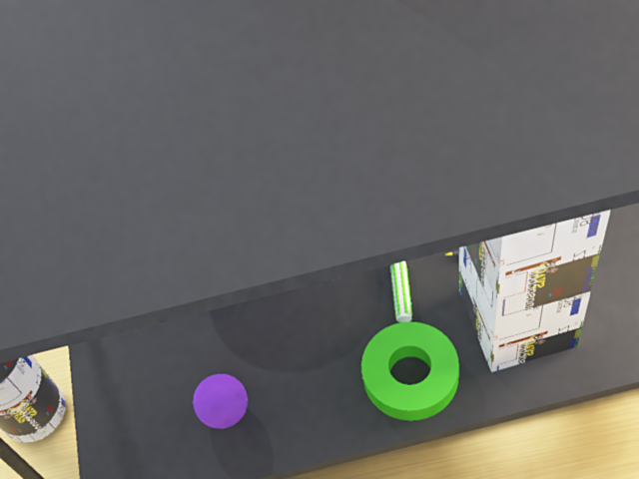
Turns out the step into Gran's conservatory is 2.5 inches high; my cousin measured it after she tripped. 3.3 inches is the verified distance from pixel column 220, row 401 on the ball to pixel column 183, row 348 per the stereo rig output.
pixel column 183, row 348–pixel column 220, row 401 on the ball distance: 3.3 inches
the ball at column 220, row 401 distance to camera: 27.7 inches
